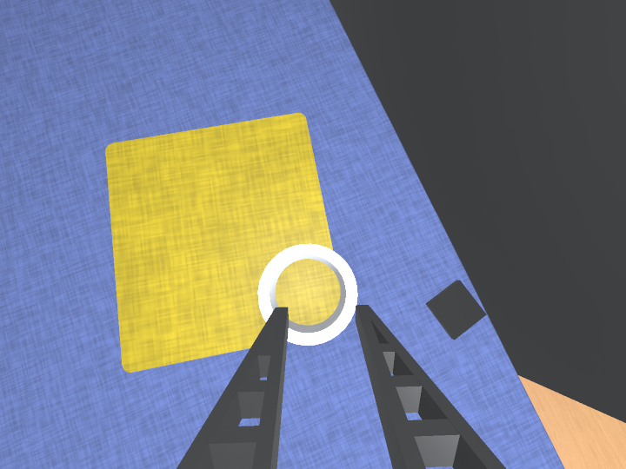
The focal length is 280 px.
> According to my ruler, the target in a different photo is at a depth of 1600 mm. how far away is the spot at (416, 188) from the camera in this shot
350 mm or so.
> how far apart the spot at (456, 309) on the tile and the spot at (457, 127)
approx 578 mm
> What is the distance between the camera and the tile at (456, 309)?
About 320 mm.
